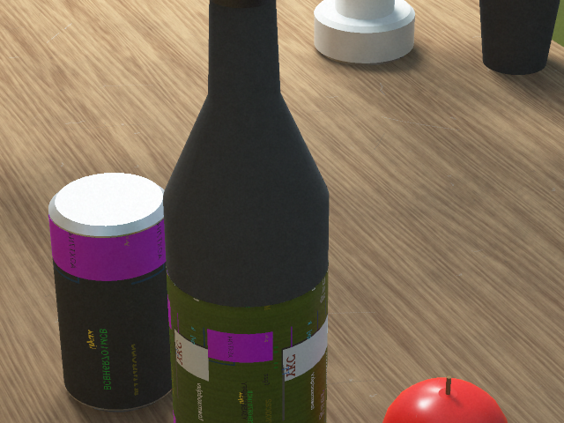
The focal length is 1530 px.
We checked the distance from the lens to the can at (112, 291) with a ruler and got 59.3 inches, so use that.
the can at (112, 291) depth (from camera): 59.3 inches
